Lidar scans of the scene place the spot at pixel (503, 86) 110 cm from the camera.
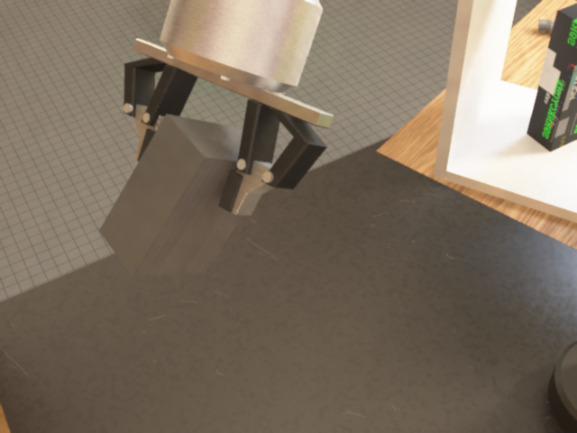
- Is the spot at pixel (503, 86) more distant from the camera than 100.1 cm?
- Yep.
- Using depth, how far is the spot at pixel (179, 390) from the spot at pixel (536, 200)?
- 49.5 cm.
